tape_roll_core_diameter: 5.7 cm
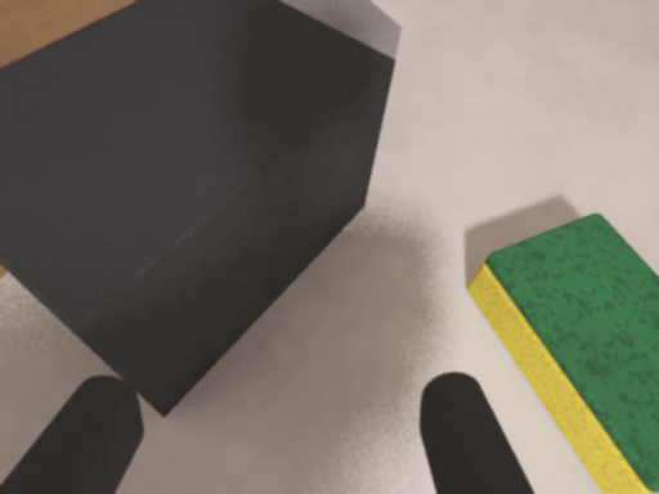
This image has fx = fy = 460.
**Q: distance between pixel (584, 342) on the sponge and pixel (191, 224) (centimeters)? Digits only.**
14.9

